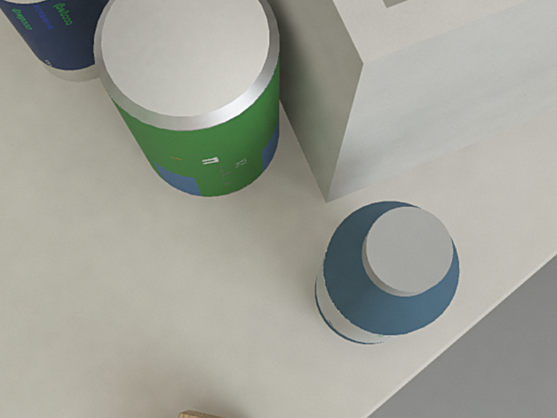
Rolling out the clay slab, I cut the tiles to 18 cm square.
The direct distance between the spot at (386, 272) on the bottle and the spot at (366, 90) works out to 6.2 cm.
